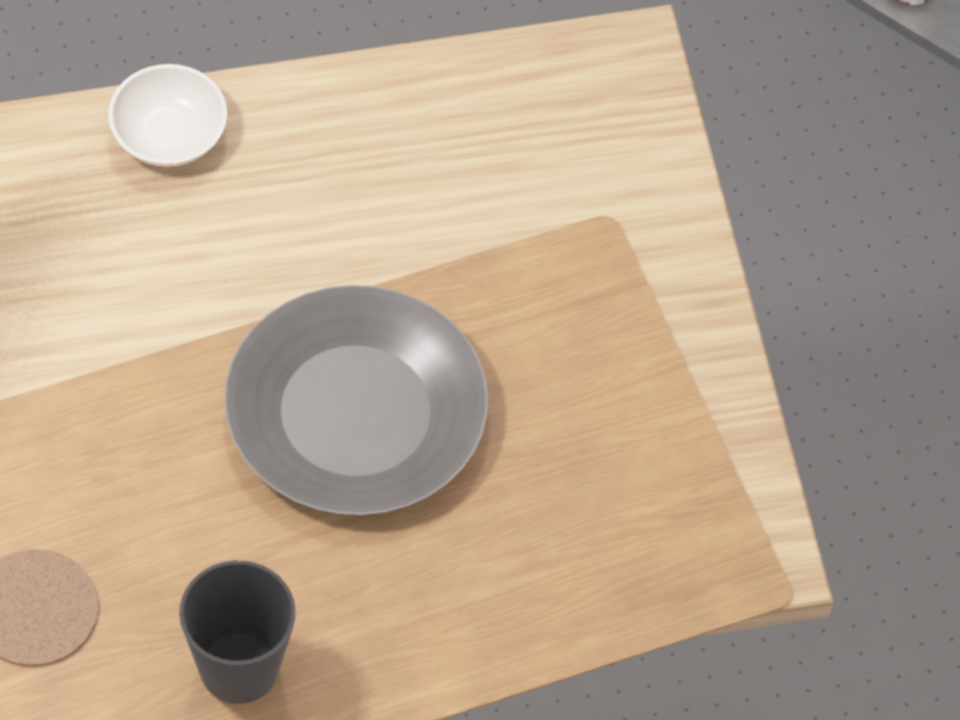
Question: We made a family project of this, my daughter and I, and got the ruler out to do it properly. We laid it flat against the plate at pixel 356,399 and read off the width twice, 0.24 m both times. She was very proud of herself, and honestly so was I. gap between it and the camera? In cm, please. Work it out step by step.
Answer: Actual size = 24.0 cm, as given
Edges: (224, 392), (485, 406)
Size in the image = √((485 − 224)² + (406 − 392)²) = 261 px
Focal length ≈ 3840 px
Distance from the camera = focal length × actual size ÷ size in the image = 3840 × 24.0 ÷ 261 = 353.1 cm
